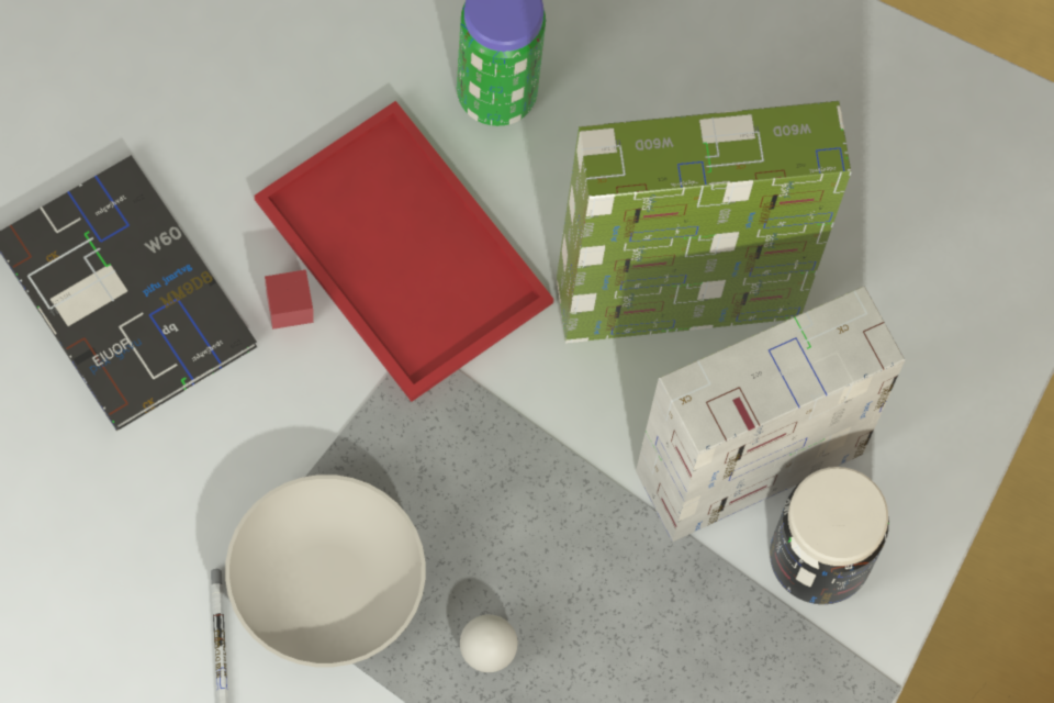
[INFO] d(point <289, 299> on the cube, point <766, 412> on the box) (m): 0.42
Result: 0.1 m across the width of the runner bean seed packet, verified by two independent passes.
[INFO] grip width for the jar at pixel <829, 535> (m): 0.08
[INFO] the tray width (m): 0.14
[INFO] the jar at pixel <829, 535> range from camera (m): 2.47
